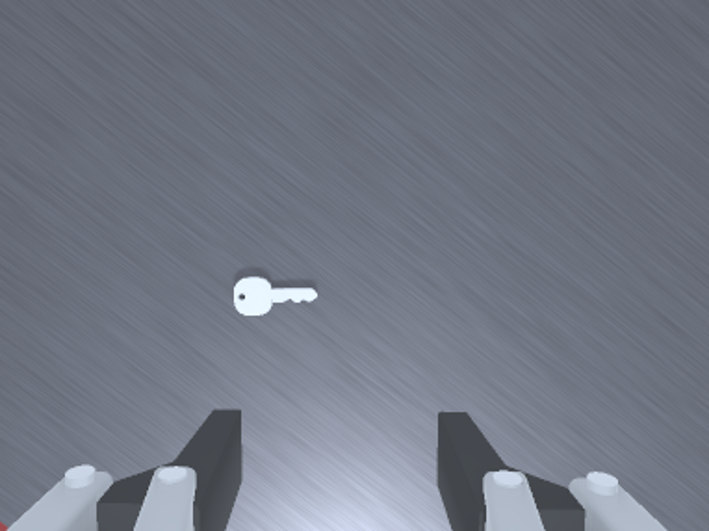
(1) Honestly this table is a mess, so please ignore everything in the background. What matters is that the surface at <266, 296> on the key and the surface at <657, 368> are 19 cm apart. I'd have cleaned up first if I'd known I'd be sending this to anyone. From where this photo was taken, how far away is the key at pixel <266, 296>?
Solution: Depth: 26.9 cm.
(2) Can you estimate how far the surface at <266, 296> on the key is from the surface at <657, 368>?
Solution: It comes to 19 cm.
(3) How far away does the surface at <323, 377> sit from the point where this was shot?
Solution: 27.8 cm from the camera.
